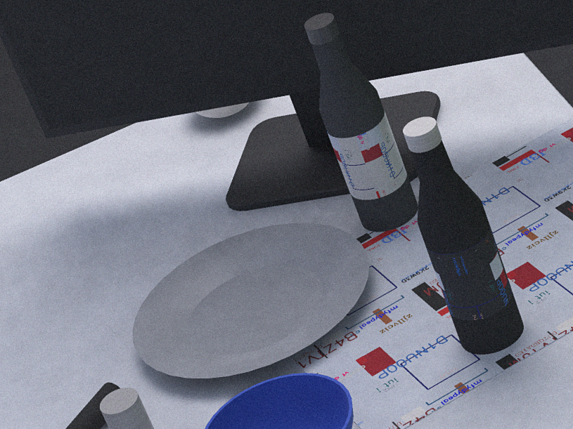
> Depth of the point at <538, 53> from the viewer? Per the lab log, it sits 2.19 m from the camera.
Depth: 2.19 m.
